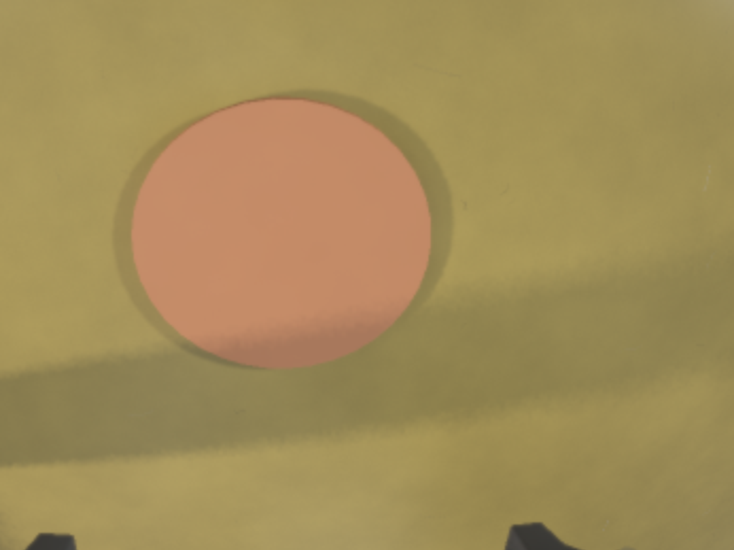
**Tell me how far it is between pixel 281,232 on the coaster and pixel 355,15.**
Approximately 7.5 cm

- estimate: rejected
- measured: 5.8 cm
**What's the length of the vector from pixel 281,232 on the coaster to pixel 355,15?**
5.8 cm

